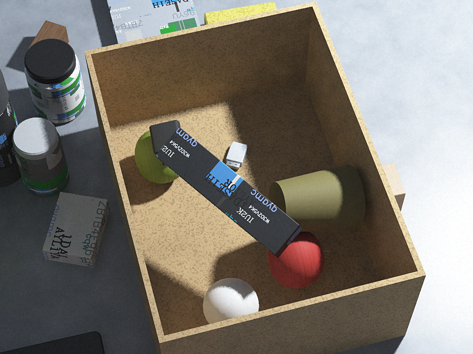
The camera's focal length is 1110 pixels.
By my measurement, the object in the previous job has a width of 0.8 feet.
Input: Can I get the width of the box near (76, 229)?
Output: 0.2 feet
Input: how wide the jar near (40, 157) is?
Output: 0.2 feet
